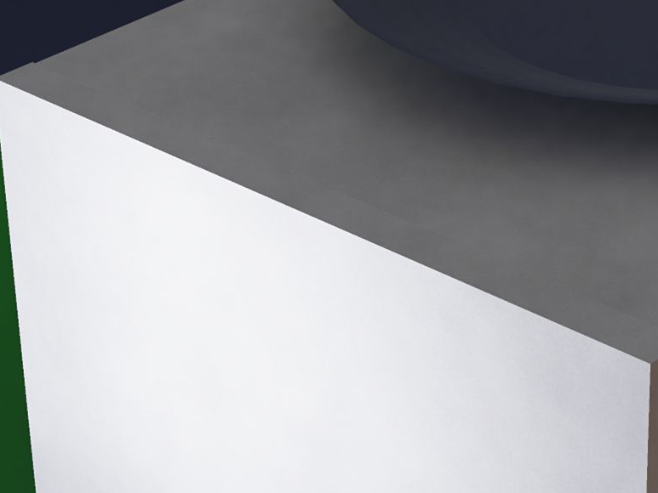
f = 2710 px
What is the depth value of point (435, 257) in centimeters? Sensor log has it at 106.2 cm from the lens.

It's 106.2 cm away.

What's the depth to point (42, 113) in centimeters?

It's 120.4 cm away.

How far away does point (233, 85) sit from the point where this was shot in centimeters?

It's 120.8 cm away.

